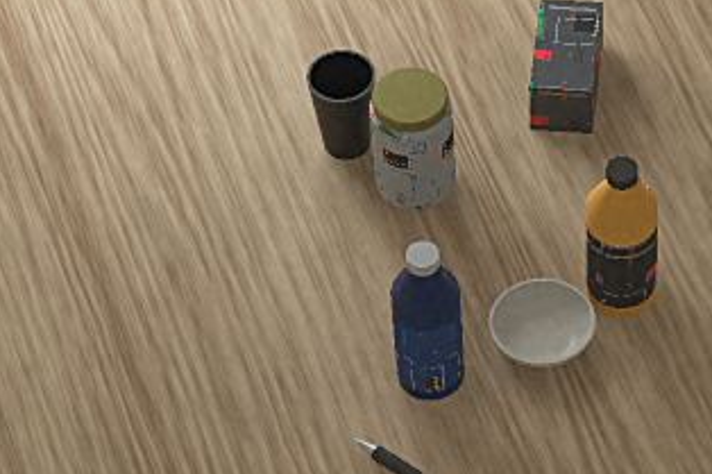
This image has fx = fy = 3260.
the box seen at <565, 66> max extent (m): 0.13
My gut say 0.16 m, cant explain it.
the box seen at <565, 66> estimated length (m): 0.13
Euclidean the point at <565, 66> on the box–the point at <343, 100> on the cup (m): 0.23
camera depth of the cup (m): 3.16
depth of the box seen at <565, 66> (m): 3.24
